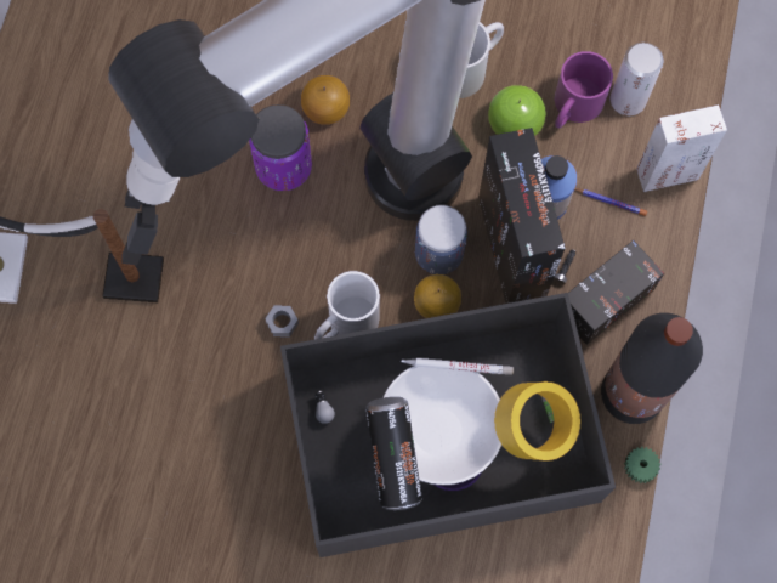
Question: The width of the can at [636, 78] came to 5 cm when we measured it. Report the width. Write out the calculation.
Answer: Real span = 5.0 cm, as given
There's nothing to calculate: the width is 5.0 cm.
